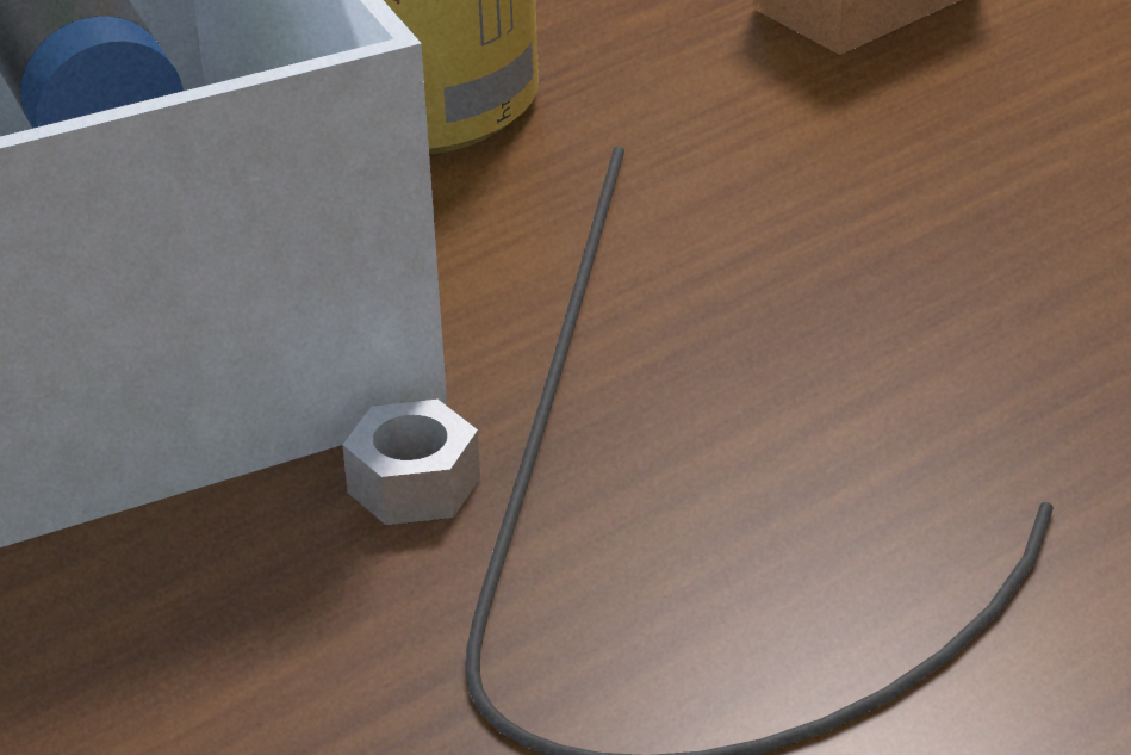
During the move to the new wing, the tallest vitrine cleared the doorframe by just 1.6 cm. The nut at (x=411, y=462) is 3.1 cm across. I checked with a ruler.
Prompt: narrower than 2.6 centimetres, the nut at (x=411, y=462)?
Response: no

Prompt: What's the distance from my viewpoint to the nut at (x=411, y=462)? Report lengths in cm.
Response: 61.8 centimetres

